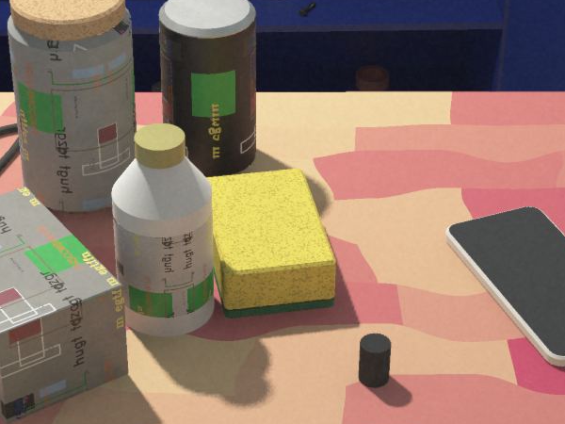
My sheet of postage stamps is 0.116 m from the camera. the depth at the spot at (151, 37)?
2.566 m.
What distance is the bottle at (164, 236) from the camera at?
0.979 m.
